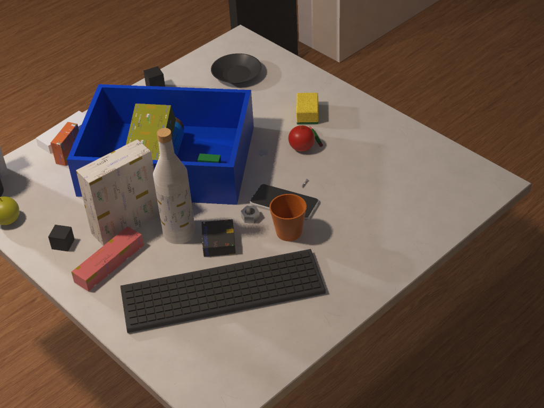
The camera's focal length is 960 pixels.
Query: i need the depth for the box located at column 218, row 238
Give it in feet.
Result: Roughly 7.2 feet from the viewpoint.
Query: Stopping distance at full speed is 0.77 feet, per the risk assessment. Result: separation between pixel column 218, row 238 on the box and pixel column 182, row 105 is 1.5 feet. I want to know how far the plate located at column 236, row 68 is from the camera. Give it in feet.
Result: Depth: 8.9 feet.
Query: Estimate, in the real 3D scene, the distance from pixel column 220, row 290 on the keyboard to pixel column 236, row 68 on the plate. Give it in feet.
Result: I get 2.8 feet.
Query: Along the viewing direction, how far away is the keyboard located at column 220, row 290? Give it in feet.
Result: That's 6.8 feet.
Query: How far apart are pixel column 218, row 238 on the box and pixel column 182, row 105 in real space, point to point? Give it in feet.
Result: Straight line: 1.5 feet.
